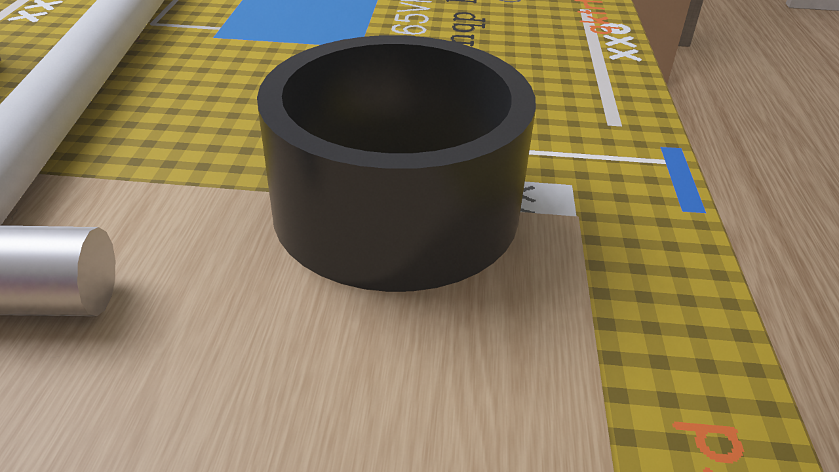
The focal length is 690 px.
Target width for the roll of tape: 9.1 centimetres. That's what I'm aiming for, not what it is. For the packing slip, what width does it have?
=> about 8.4 centimetres
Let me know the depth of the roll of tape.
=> about 20.2 centimetres
